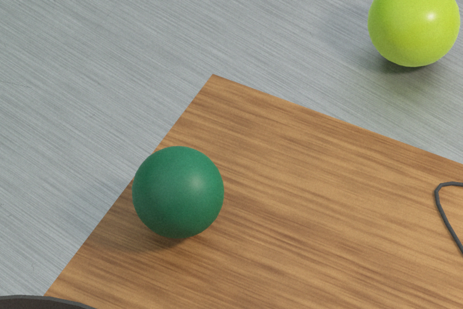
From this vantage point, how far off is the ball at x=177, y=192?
Looks like 96.1 centimetres.
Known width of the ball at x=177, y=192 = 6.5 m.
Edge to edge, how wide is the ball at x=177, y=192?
It looks closer to 6.5 centimetres, so I'd double-check that 6.5 m.
